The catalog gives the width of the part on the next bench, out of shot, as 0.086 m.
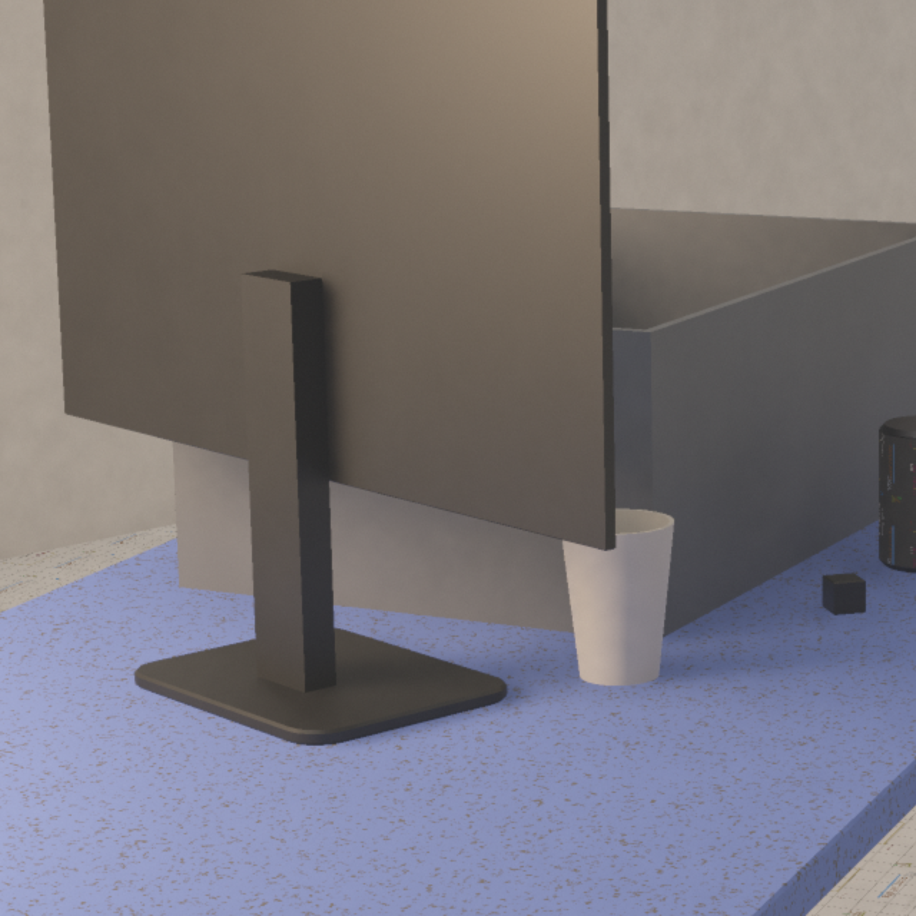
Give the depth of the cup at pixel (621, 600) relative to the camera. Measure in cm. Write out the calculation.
True span ~ 6.4 cm
Edge pixels: (570, 597), (666, 597)
Apparent span = 666 - 570 = 96 px
Focal length ~ 3110 px
Depth = focal length * true span / apparent span = 3110 * 6.4 / 96 = 207.3 cm
